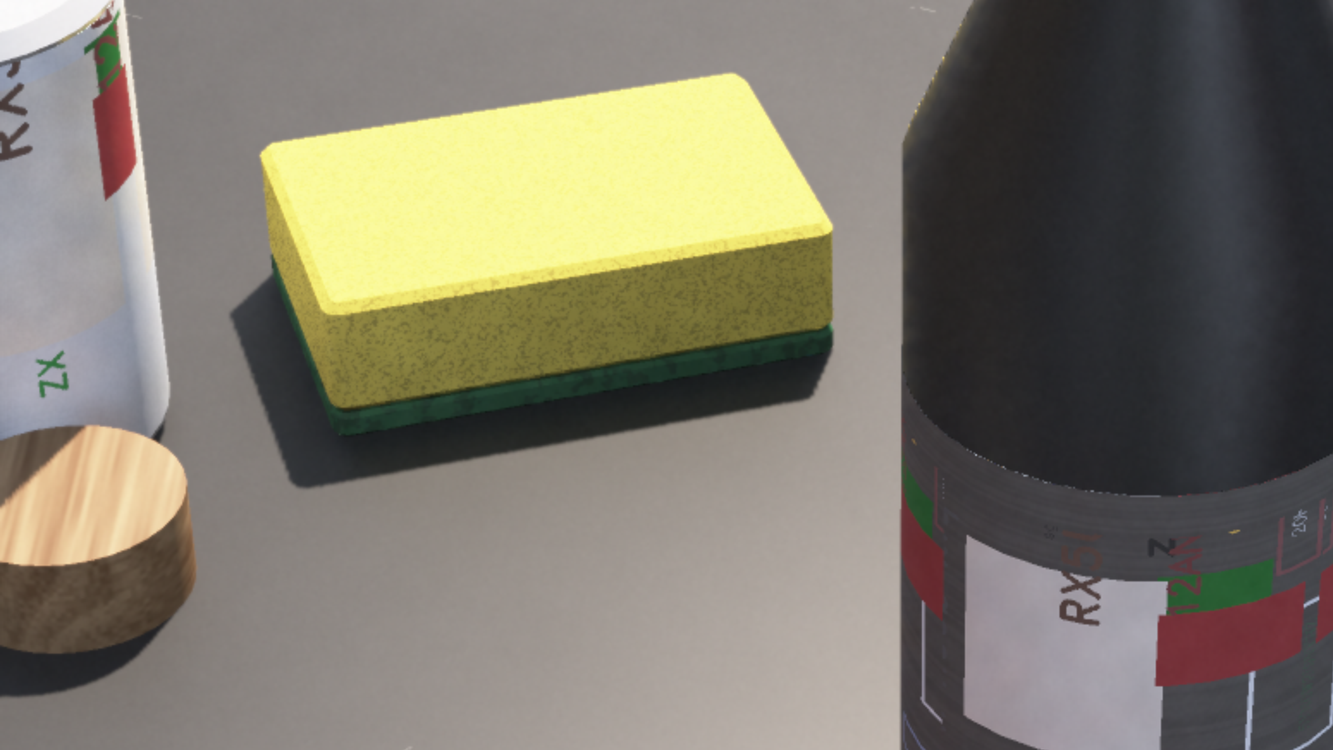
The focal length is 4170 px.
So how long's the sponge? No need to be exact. 5 inches
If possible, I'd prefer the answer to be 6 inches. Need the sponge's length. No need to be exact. 5 inches
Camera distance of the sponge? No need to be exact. 35 inches
